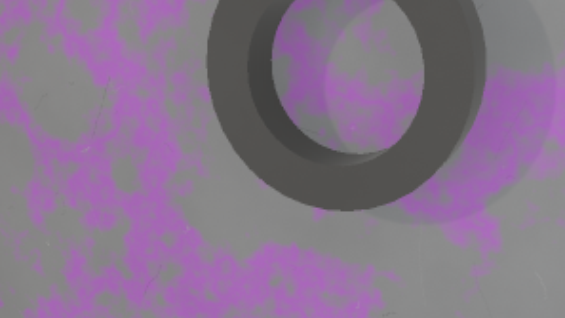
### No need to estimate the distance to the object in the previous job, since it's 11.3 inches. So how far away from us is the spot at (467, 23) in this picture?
11.6 inches or so.

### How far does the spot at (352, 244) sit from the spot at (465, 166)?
approx 2.5 inches

